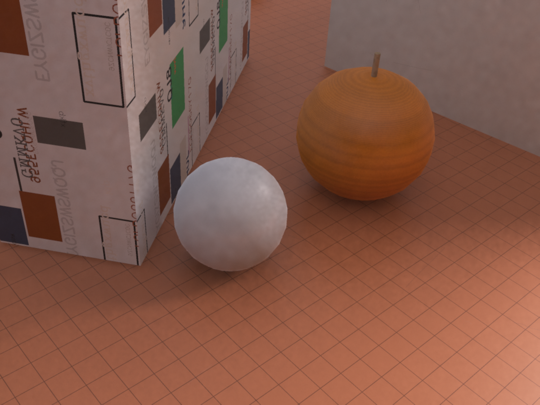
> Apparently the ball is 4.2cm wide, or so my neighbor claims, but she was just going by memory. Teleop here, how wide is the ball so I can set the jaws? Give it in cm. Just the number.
4.1
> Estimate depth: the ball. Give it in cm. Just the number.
22.5
